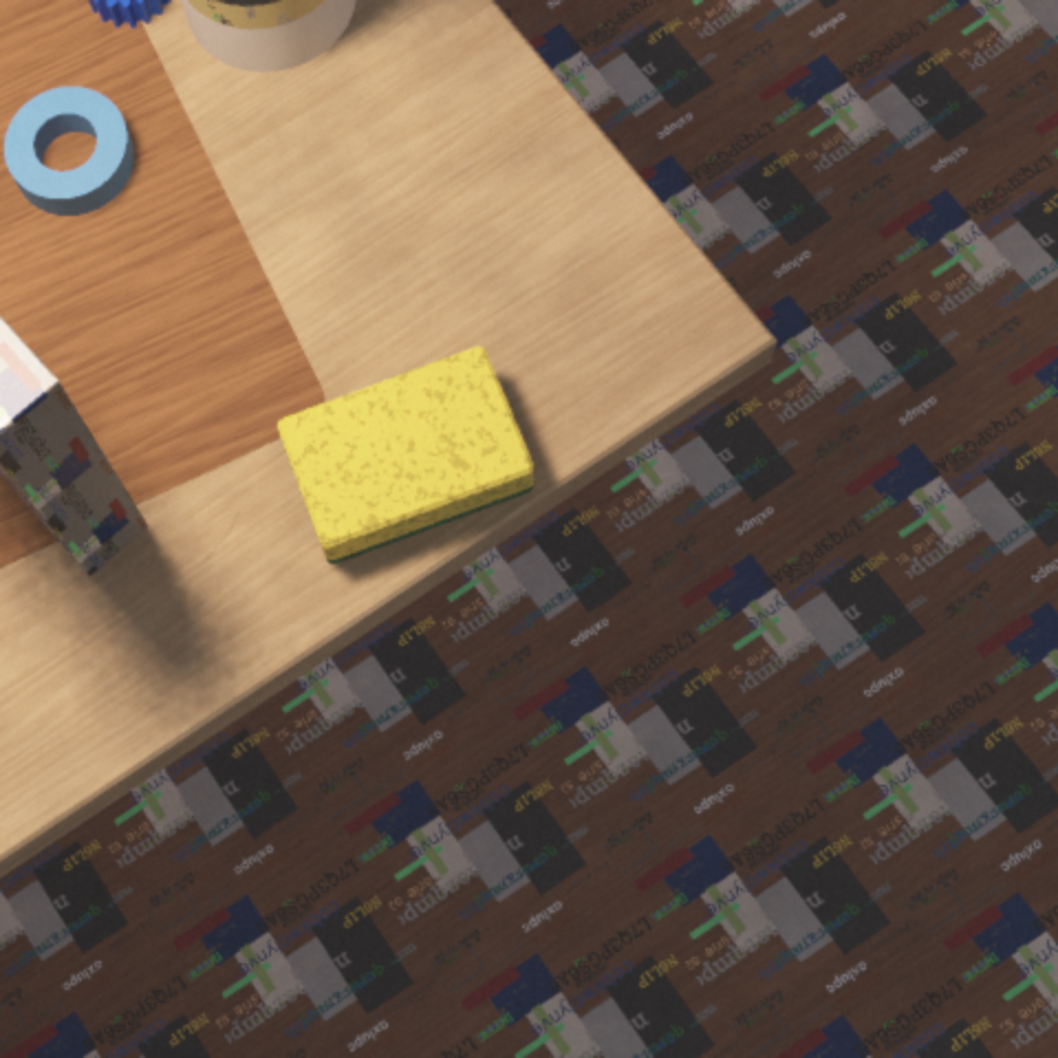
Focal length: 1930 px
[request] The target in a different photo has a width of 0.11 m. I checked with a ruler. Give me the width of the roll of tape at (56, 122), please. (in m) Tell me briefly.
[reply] That'd be about 0.06 m.
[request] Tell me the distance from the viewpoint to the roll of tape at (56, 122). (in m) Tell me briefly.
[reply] Roughly 0.956 m.
